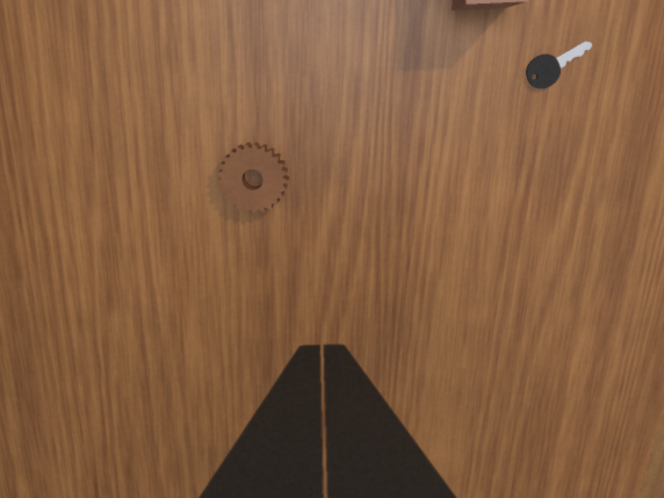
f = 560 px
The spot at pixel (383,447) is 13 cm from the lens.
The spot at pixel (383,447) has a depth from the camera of 13 cm.
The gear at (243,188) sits 53 cm from the camera.
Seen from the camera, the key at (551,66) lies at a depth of 51 cm.
